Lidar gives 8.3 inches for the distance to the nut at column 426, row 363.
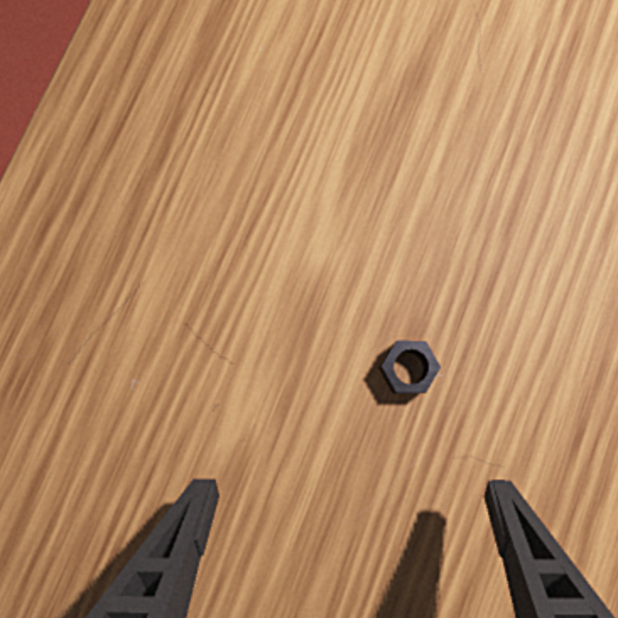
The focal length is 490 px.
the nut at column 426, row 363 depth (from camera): 8.3 inches
